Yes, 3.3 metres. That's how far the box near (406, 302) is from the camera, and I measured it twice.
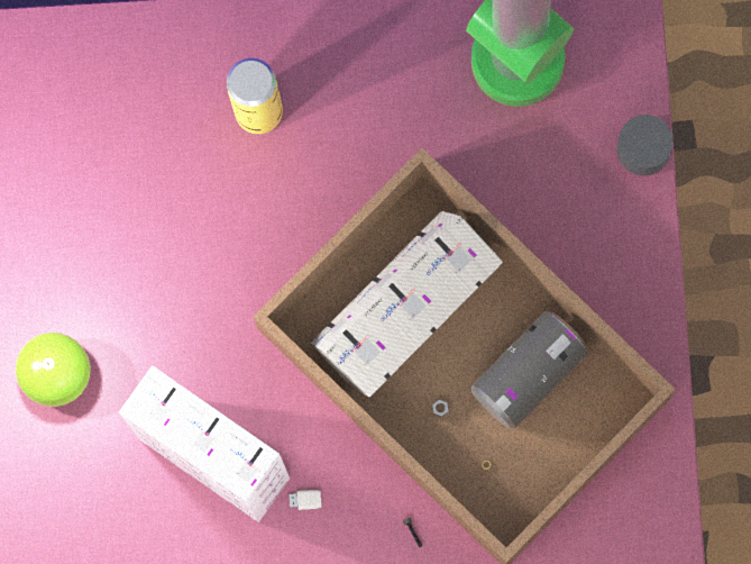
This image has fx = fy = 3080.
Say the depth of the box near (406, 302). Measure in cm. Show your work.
Depth = 330.0 cm (given)
Answer: 330.0 cm
